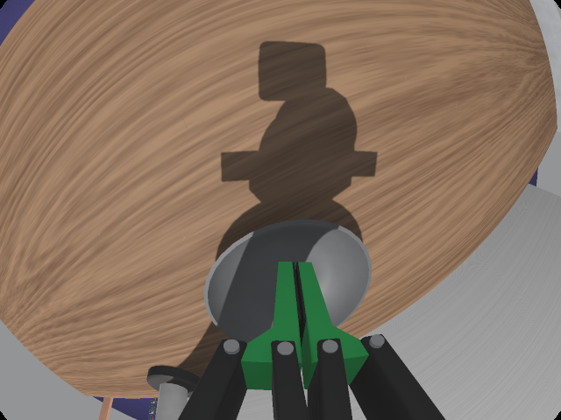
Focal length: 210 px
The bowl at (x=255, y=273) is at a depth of 184 mm.
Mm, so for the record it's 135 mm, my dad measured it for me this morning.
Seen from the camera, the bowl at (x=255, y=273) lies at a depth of 135 mm.
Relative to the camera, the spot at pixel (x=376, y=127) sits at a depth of 119 mm.
